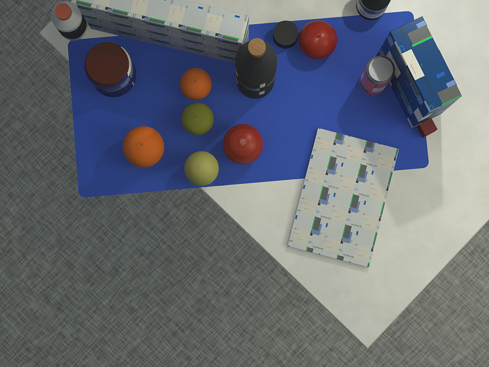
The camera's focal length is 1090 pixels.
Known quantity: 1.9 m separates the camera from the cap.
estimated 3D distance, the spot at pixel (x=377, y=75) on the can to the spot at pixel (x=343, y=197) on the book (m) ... 0.2
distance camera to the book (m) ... 1.9
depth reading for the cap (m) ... 1.9
